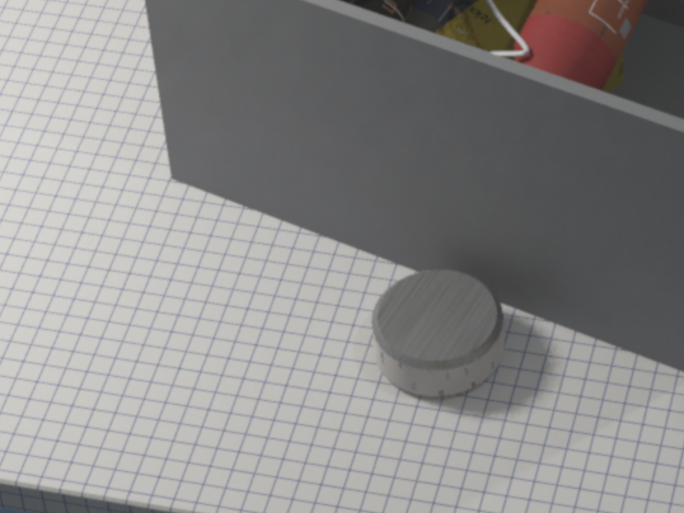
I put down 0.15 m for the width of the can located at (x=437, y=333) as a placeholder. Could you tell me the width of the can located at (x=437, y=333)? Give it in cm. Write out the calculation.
Depth ≈ 185.2 cm
Opposite edges: (372, 337), (503, 328)
Span in the image = √((503 - 372)² + (337 - 328)²) = 131 px
Focal length ≈ 2890 px
Physical span = depth · span in the image / focal length = 185.2 · 131 / 2890 = 8.4 cm
